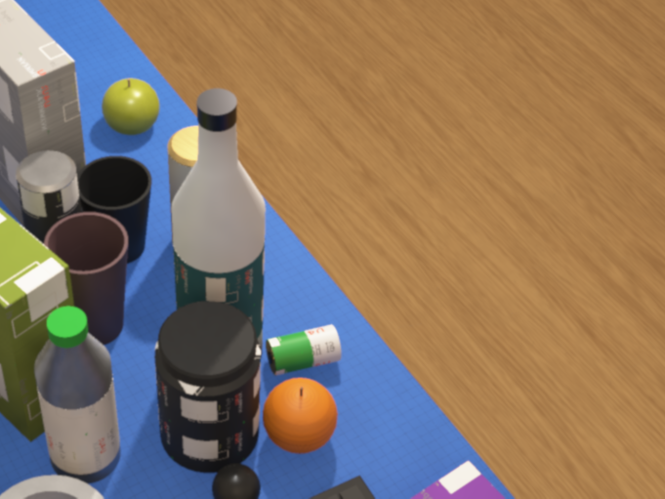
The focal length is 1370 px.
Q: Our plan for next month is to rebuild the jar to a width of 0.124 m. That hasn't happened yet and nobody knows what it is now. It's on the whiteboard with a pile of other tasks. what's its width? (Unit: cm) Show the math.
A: Depth ≈ 109.1 cm
Opposite edges: (156, 387), (259, 387)
Apparent size = 259 - 156 = 103 px
Actual size = depth · apparent size / focal length = 109.1 · 103 / 1370 = 8.2 cm
